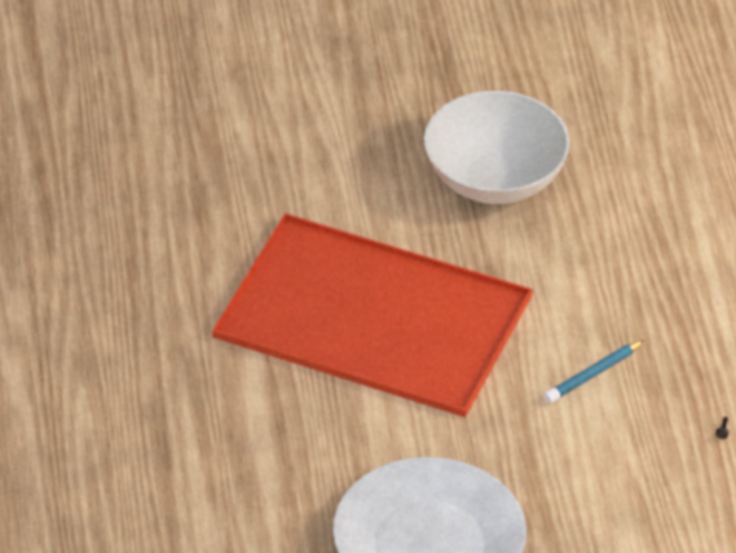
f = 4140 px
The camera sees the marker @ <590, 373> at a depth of 4.54 m.
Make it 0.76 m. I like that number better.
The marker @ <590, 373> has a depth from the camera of 4.54 m.
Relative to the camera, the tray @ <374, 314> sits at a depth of 4.61 m.
